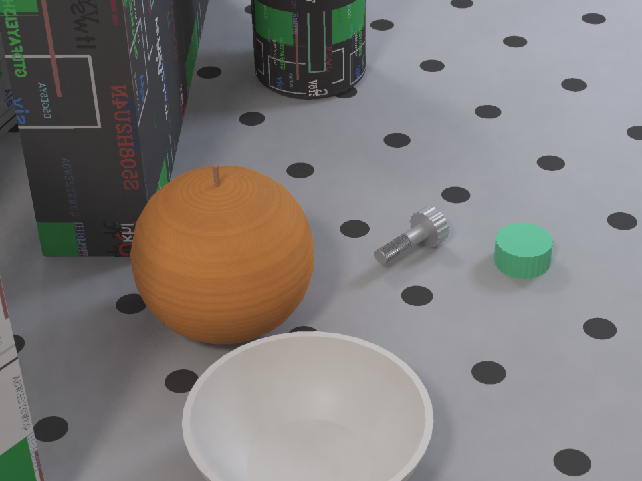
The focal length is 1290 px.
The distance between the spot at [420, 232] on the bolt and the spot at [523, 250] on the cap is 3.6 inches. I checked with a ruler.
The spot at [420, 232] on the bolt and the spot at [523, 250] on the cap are 3.6 inches apart.
